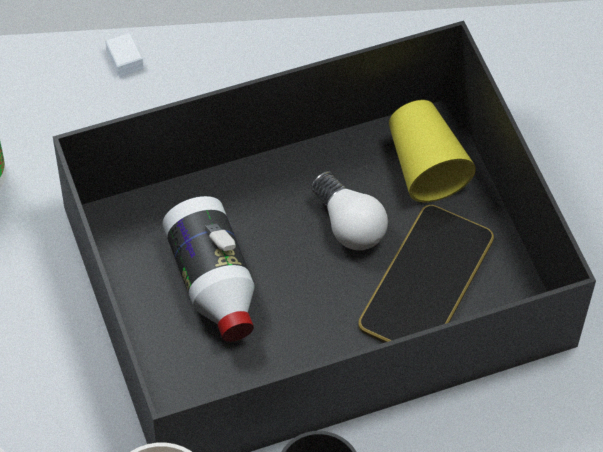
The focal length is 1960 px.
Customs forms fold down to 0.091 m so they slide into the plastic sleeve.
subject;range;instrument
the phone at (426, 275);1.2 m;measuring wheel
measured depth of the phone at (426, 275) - 1.2 m
